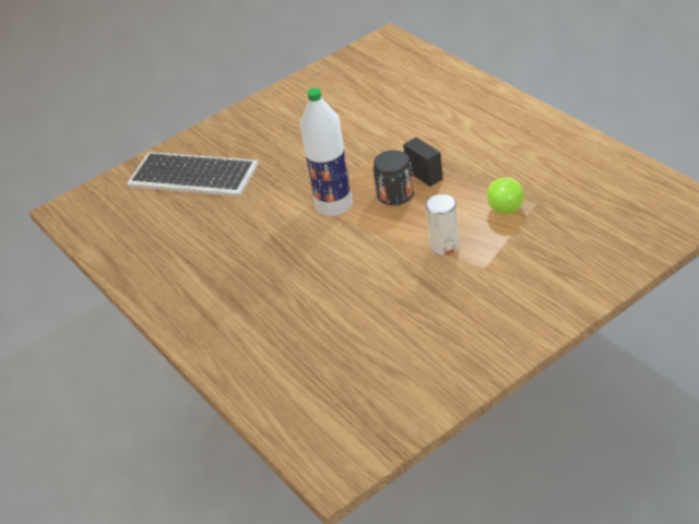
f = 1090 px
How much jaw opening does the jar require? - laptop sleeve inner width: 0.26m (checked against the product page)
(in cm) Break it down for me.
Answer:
Distance from the camera: about 247.1 cm
Endpoints: (375, 180), (412, 175)
Apparent size = sqrt((412 - 375)^2 + (180 - 175)^2) = 37 px
True size = distance from the camera * apparent size / focal length = 247.1 * 37 / 1090 = 8.4 cm
